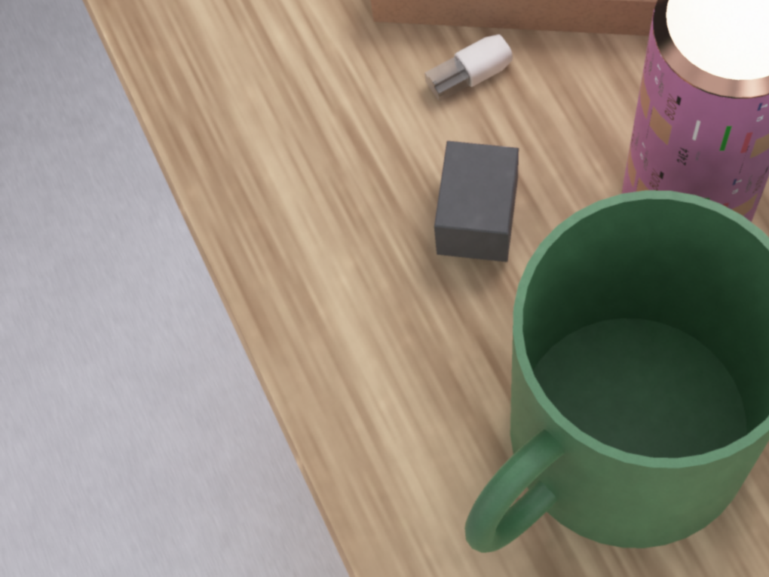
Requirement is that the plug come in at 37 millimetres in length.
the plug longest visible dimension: 38 millimetres.
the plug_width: 15 millimetres.
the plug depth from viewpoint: 584 millimetres.
